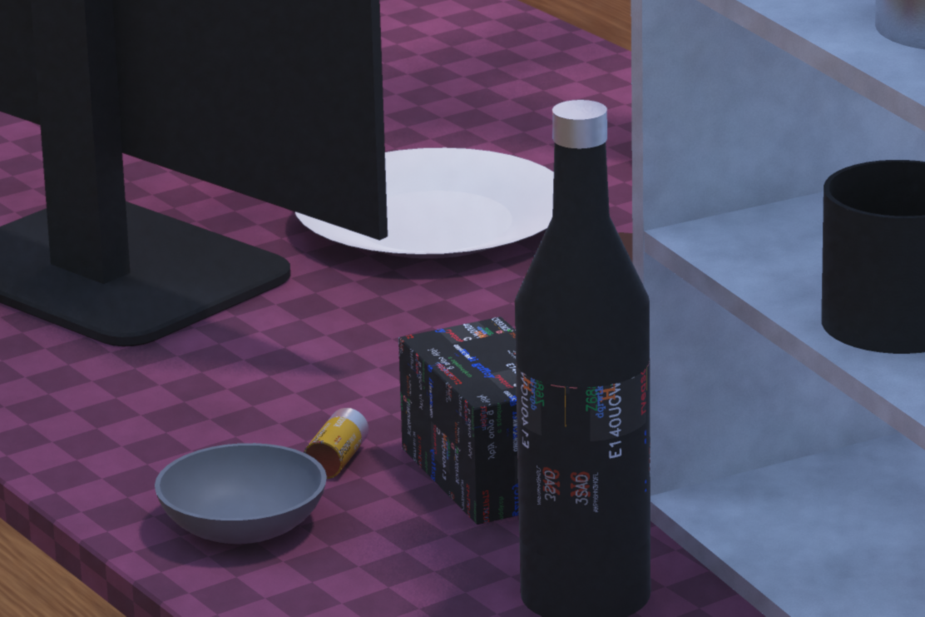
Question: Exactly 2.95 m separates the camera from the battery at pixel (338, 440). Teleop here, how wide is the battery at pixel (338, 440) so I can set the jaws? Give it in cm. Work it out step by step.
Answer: Distance = 295.0 cm, as given
Endpoints: (321, 428), (353, 453)
Apparent size = √((353 − 321)² + (453 − 428)²) = 41 px
Focal length ≈ 3630 px
Actual size = distance × apparent size ÷ focal length = 295.0 × 41 ÷ 3630 = 3.3 cm
